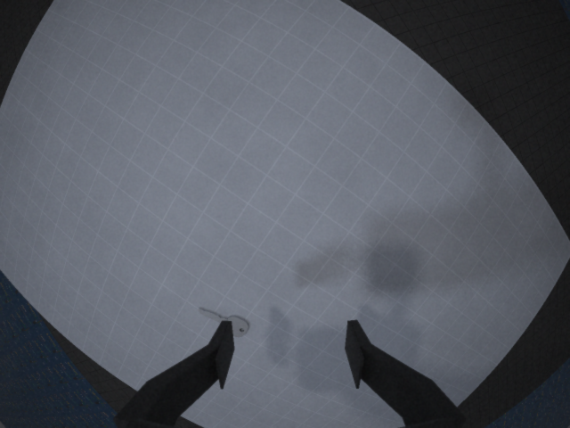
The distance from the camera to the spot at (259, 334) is 22.5cm.
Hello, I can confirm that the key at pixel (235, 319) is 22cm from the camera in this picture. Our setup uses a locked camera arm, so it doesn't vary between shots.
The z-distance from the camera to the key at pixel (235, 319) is 22cm.
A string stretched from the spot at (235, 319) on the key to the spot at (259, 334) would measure 2.6cm.
